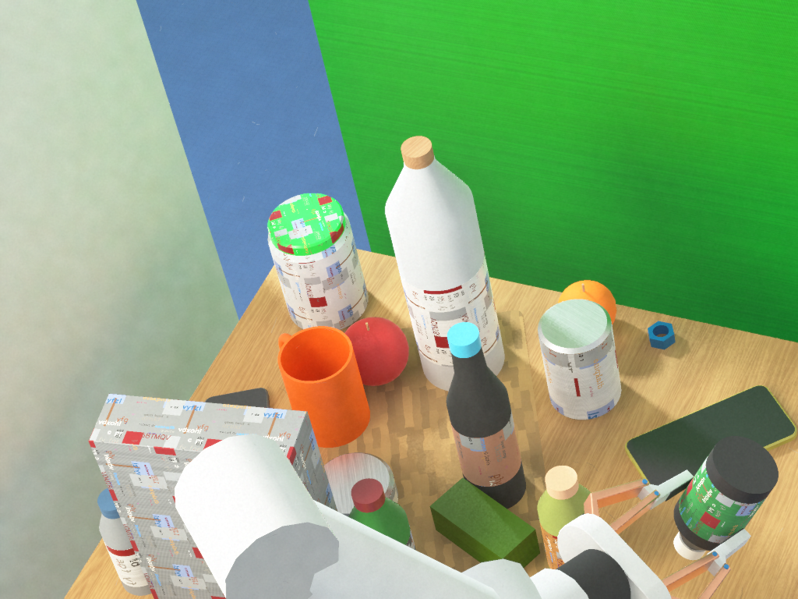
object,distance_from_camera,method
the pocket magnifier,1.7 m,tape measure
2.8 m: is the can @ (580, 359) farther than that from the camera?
no
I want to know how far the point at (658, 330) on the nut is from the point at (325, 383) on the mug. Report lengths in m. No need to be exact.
approx. 0.4 m
